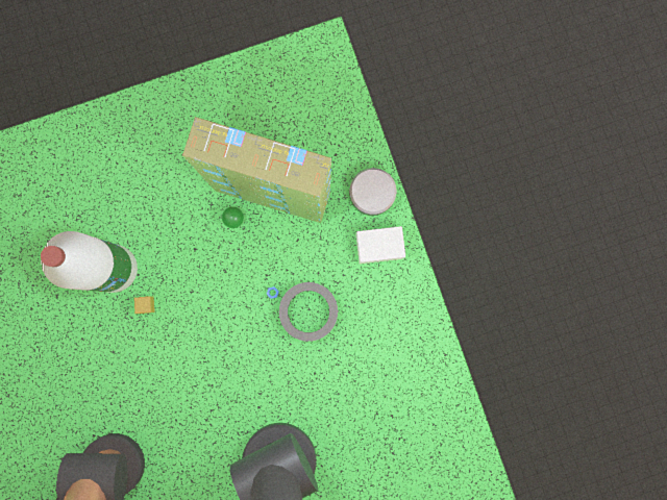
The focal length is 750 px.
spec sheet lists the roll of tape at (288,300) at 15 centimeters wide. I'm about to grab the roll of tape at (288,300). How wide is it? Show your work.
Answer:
True size = 15.0 cm (as stated)
So the width is 15.0 cm.
